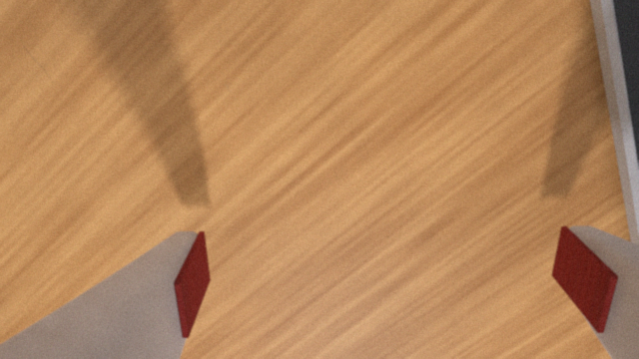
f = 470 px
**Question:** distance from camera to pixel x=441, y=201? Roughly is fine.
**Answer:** 14 centimeters.

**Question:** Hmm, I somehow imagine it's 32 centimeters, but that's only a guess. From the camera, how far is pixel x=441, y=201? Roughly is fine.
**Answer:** 14 centimeters.

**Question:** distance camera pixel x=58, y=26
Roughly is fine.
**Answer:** 12 centimeters.

